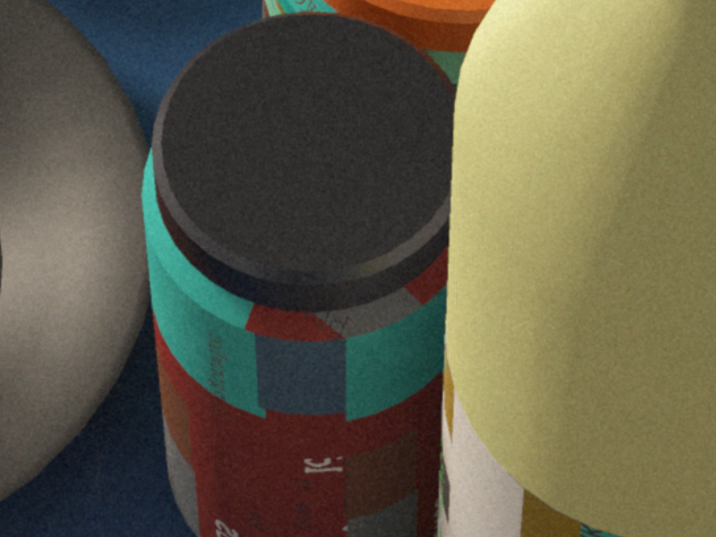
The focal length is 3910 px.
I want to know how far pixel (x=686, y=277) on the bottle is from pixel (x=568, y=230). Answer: Estimated: 0.8 inches.
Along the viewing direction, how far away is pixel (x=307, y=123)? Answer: About 30.6 inches from the camera.
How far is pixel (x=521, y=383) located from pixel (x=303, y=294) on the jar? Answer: They're about 3.3 inches apart.
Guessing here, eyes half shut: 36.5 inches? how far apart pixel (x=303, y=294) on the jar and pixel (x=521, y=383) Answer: Straight line: 3.3 inches.
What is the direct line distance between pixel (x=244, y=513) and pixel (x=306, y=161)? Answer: That's roughly 4.3 inches.
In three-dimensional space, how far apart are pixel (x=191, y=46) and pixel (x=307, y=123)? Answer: It's about 7.2 inches.
